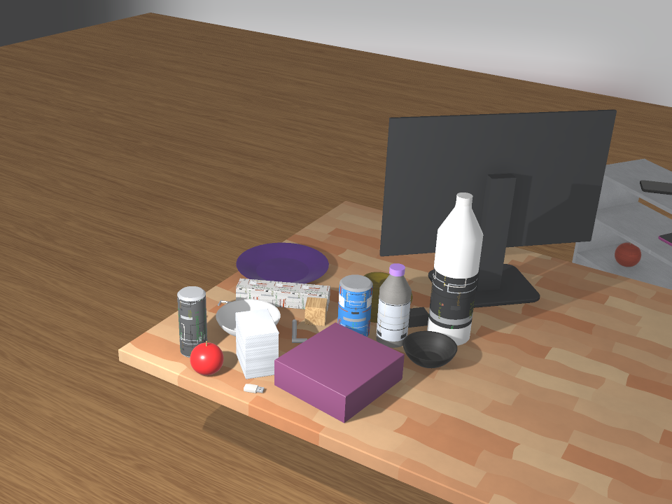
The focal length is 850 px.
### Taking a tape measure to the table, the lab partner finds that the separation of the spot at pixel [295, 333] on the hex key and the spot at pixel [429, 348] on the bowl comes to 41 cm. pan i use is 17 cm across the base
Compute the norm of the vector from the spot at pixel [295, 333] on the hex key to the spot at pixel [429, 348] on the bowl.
41 cm

